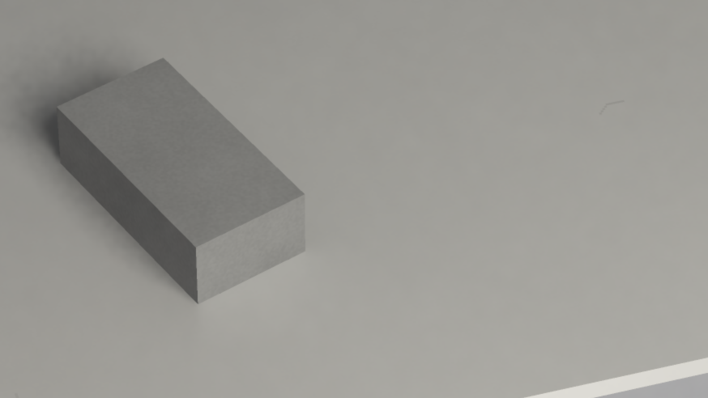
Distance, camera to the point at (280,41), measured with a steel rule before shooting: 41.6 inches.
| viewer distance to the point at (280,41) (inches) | 41.6 |
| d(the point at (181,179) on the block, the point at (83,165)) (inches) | 1.4 |
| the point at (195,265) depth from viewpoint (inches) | 38.3 |
